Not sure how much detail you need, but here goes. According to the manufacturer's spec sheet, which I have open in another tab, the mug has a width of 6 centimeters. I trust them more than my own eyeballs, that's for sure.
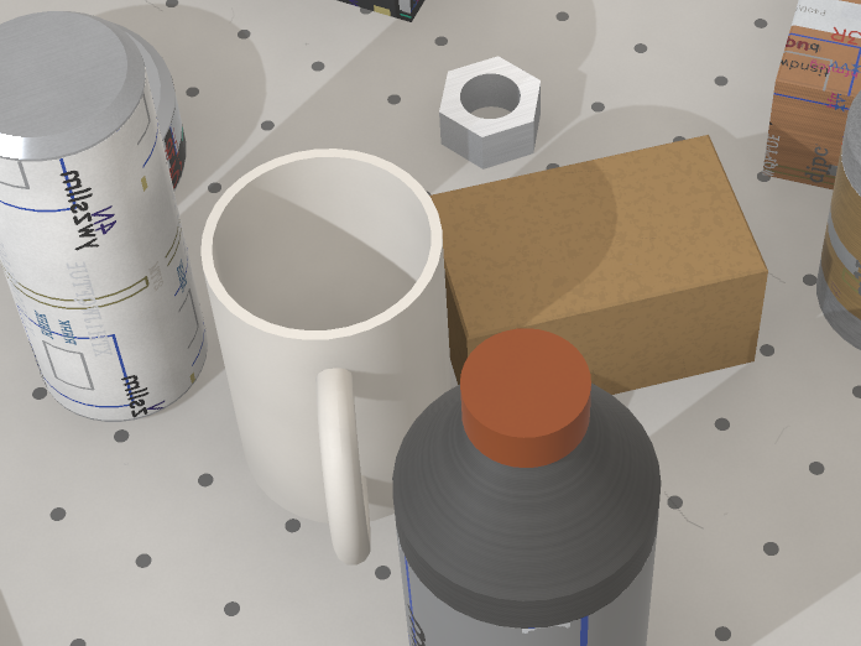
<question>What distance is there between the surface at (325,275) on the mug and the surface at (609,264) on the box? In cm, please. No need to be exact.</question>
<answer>8 centimeters</answer>
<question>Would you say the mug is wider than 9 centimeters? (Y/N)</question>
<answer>N</answer>
